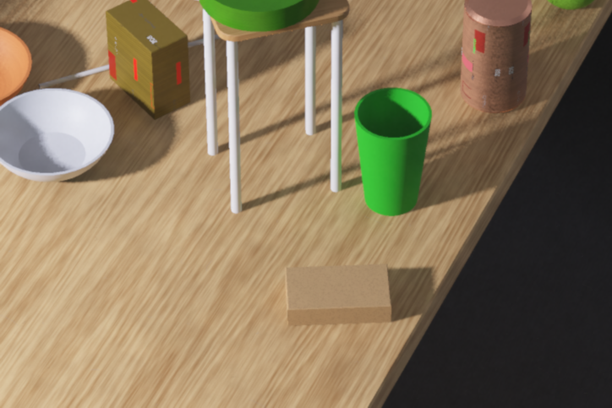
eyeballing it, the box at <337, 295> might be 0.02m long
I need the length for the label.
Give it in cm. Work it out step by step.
Depth ~ 269.2 cm
Edge pixels: (285, 296), (389, 292)
Apparent size = sqrt((389 - 285)**2 + (296 - 292)**2) = 104 px
Focal length ~ 2920 px
Real size = depth * apparent size / focal length = 269.2 * 104 / 2920 = 9.6 cm
